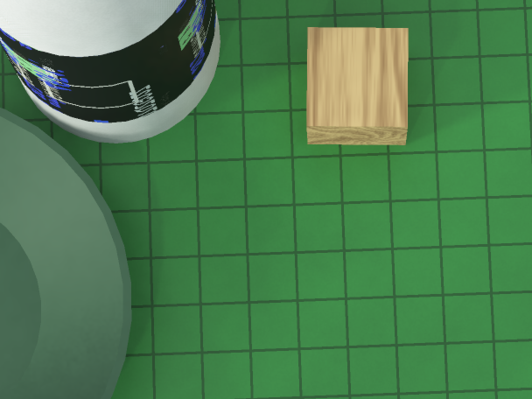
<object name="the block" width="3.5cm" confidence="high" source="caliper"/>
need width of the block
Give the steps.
Actual size ≈ 3.5 cm (your figure)
Answer: 3.5 cm
